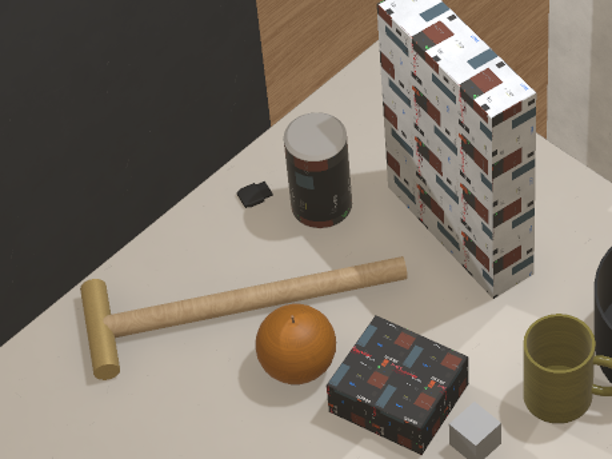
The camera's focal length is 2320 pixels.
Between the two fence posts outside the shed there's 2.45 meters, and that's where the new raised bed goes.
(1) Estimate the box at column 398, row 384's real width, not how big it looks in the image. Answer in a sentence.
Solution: The physical width of the box at column 398, row 384 comes out to 0.12 meters.
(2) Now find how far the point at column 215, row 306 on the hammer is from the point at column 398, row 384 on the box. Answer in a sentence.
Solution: In the real scene, the point at column 398, row 384 on the box and the point at column 215, row 306 on the hammer are separated by 0.23 meters, point to point.
